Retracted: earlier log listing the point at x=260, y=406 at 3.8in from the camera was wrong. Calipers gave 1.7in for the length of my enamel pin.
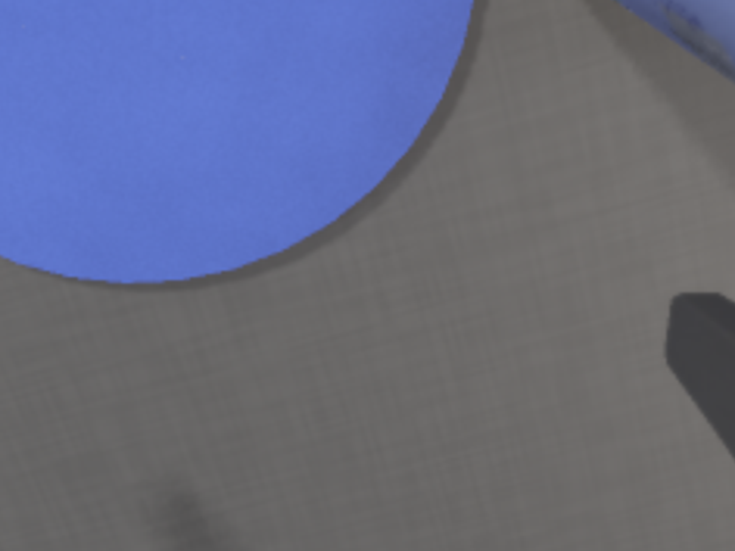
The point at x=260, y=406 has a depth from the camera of 7.9in.
